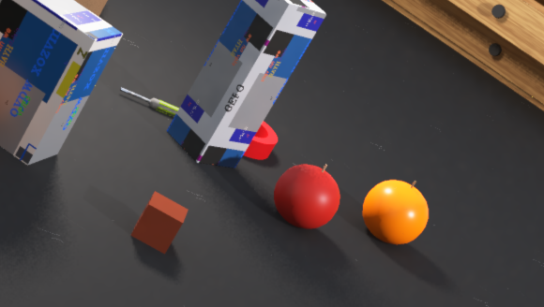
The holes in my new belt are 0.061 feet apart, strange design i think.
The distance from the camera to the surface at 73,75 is 4.8 feet.
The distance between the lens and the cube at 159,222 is 4.8 feet.
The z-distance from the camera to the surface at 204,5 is 7.8 feet.
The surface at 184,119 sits 5.8 feet from the camera.
